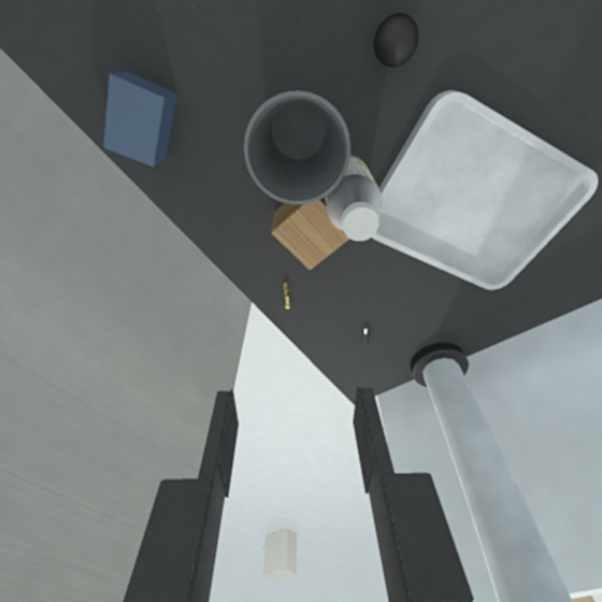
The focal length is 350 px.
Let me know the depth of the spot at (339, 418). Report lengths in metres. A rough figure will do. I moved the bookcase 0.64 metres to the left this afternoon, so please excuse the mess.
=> 1.91 metres
